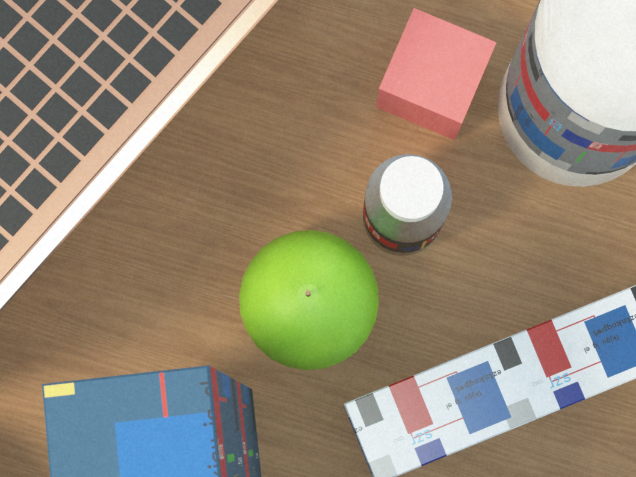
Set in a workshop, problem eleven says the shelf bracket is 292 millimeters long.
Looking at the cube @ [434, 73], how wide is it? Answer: about 46 millimeters
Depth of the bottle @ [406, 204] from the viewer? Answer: about 739 millimeters
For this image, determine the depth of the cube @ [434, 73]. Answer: about 801 millimeters
